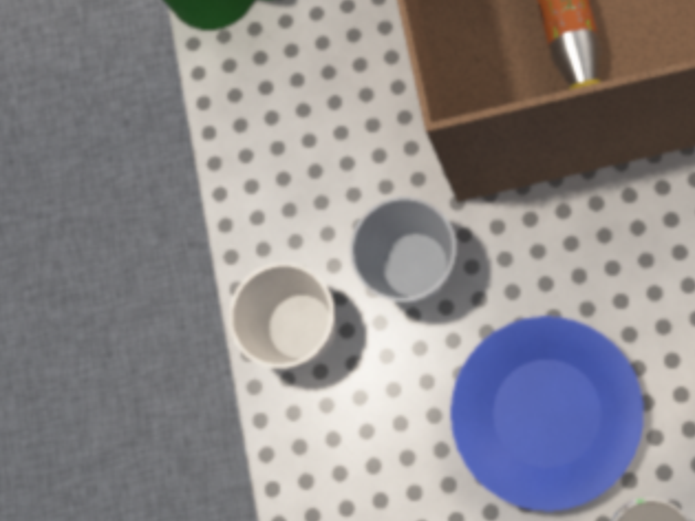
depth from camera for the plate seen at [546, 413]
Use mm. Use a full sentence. The distance between the lens and the plate seen at [546, 413] is 1067 mm.
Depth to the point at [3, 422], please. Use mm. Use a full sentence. In camera coordinates, the point at [3, 422] has a depth of 1897 mm.
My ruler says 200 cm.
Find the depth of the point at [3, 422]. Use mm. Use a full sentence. The z-distance from the camera to the point at [3, 422] is 2000 mm.
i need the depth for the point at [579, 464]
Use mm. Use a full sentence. The camera is separated from the point at [579, 464] by 1108 mm.
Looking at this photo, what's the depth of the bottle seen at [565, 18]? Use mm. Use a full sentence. The camera sees the bottle seen at [565, 18] at a depth of 1147 mm.
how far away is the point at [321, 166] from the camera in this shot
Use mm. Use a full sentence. The z-distance from the camera to the point at [321, 166] is 1219 mm.
